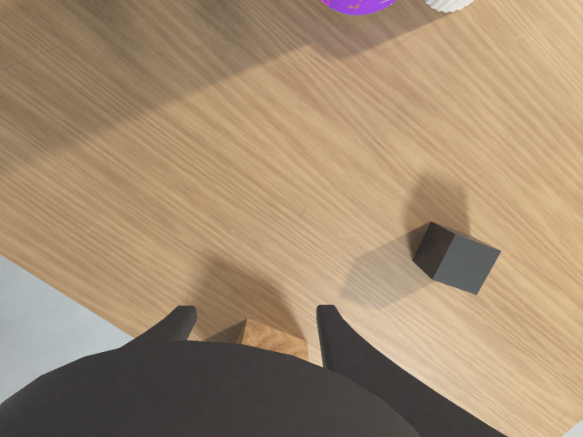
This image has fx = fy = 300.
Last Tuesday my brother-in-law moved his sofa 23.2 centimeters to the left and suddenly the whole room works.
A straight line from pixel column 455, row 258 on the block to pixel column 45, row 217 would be 20.3 centimeters long.
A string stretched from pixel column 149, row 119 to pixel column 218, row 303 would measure 10.1 centimeters.
